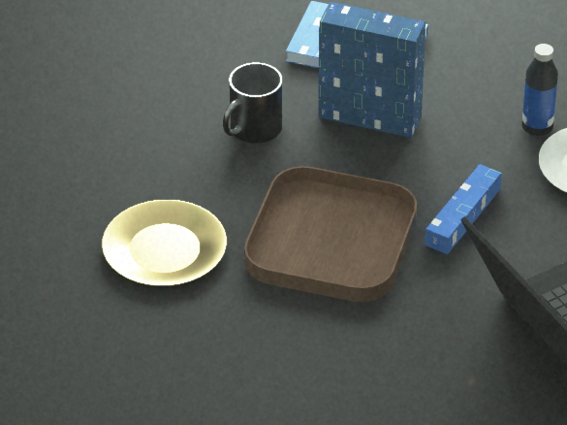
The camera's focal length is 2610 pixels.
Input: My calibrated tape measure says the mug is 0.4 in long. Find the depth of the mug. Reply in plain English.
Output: The depth is 13.9 feet.
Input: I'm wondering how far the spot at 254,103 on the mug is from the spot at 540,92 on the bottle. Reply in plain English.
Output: My estimate is 1.5 feet.
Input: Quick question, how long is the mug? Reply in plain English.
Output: It looks closer to 0.4 feet, so I'd double-check that 0.4 in.
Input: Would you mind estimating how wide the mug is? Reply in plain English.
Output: Just about 0.3 feet.
